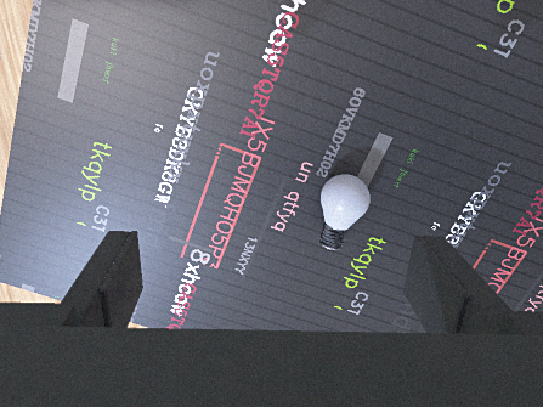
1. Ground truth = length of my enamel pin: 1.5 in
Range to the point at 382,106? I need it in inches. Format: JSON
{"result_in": 8.3}
